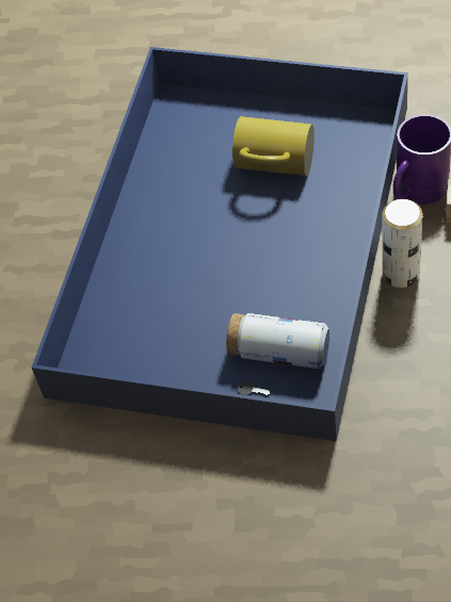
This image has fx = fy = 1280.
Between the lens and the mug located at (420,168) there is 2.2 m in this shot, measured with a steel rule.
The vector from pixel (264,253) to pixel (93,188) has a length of 0.4 m.
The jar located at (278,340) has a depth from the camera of 2 m.
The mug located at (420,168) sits 2.2 m from the camera.
